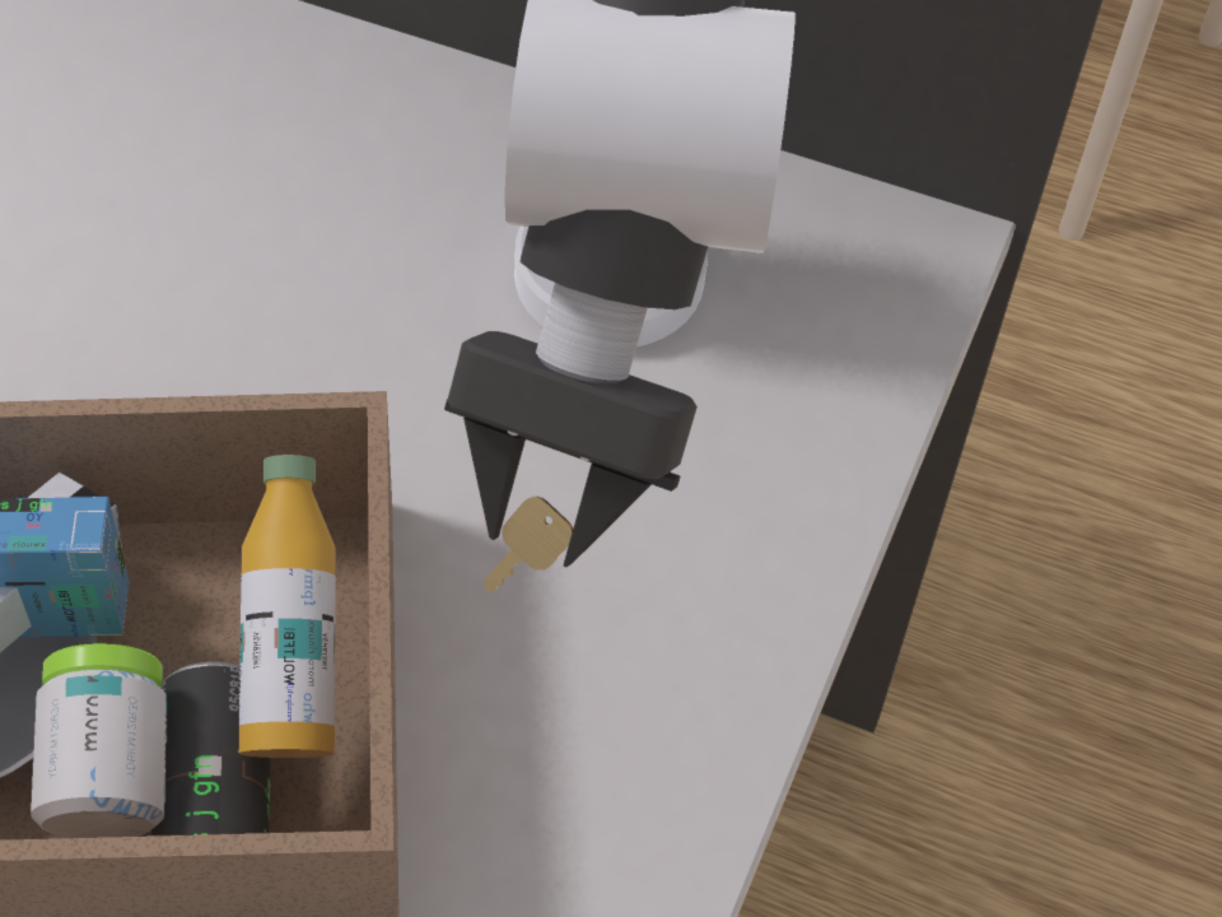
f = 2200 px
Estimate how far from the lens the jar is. ~1187 mm
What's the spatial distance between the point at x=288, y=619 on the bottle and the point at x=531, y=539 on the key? ~275 mm
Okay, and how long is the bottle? ~172 mm
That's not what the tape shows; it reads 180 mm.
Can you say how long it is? 180 mm
